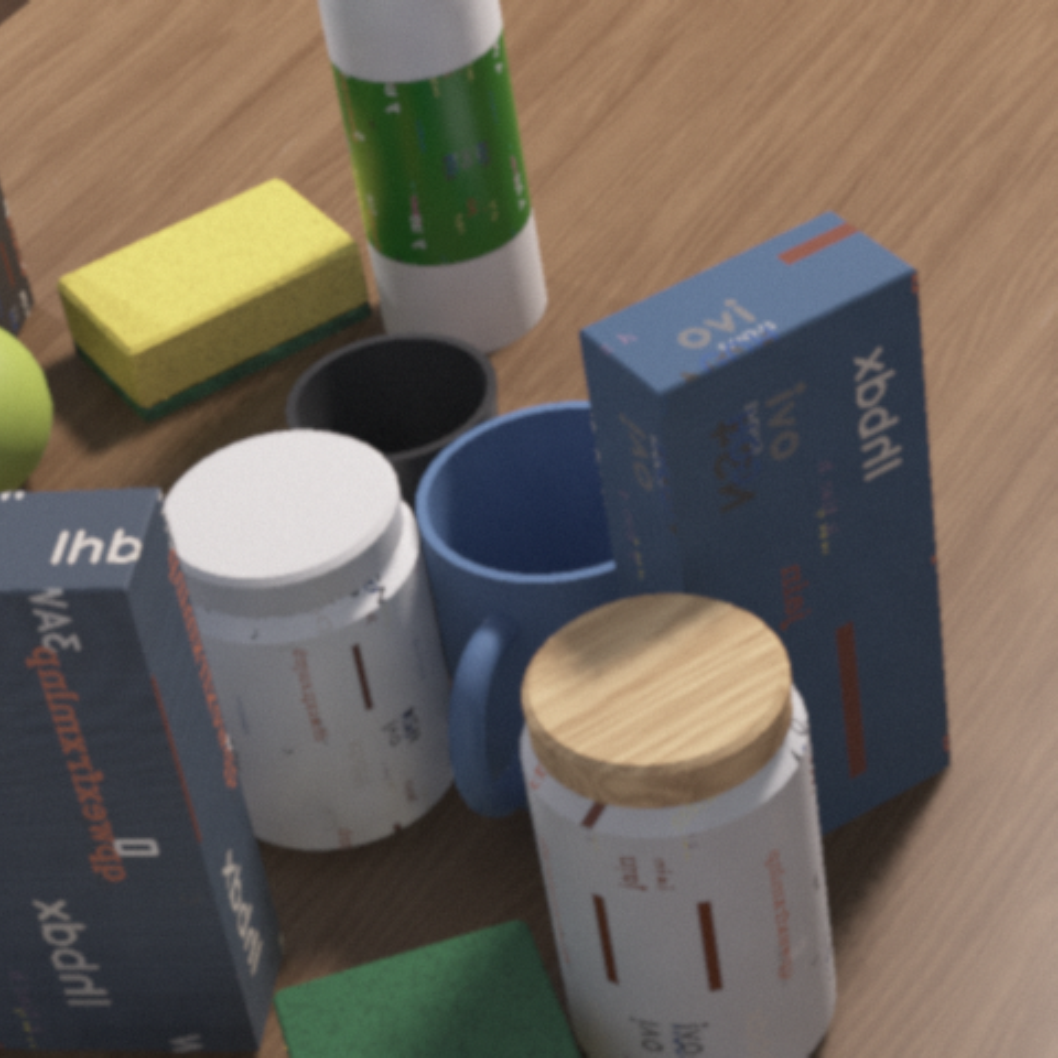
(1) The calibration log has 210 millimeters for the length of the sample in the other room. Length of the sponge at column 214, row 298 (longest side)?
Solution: 107 millimeters
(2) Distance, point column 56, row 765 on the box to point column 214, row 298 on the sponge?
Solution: 332 millimeters
